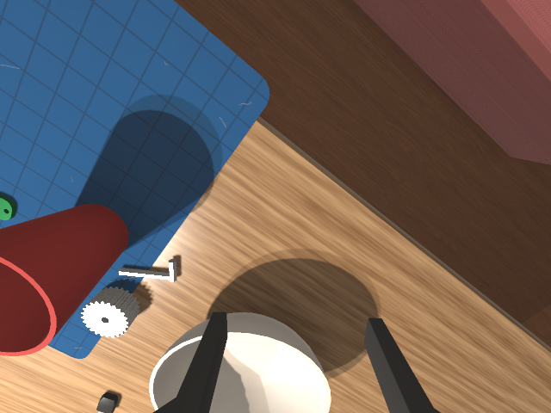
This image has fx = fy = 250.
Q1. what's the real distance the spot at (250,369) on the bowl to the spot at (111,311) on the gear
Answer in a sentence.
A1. The straight-line distance between the spot at (250,369) on the bowl and the spot at (111,311) on the gear is 5.7 inches.

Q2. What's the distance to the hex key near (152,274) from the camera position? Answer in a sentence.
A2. The z-distance from the camera to the hex key near (152,274) is 8.5 inches.

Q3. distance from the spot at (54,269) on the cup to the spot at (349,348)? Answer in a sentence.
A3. The spot at (54,269) on the cup and the spot at (349,348) are 9.7 inches apart.

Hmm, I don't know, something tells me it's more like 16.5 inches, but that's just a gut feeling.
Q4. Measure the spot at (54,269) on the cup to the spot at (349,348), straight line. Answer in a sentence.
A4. From the spot at (54,269) on the cup to the spot at (349,348) it is 9.7 inches.

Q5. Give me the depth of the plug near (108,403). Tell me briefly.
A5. The depth of the plug near (108,403) is 10.9 inches.

